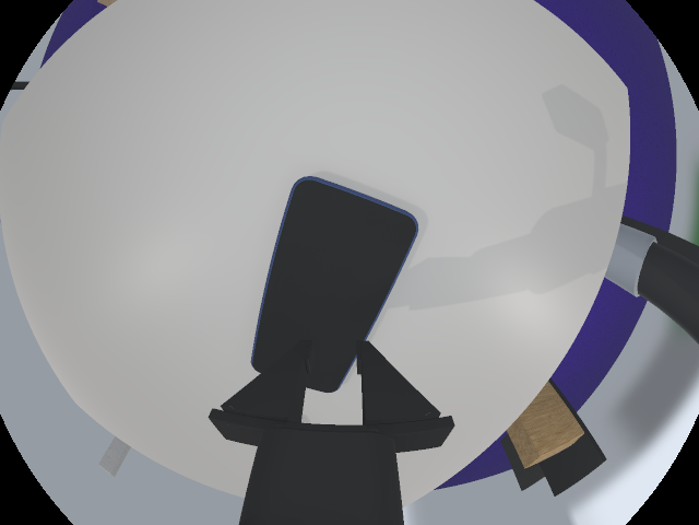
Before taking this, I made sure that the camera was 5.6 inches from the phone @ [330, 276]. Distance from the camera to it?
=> 5.6 inches
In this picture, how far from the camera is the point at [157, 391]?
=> about 8.3 inches
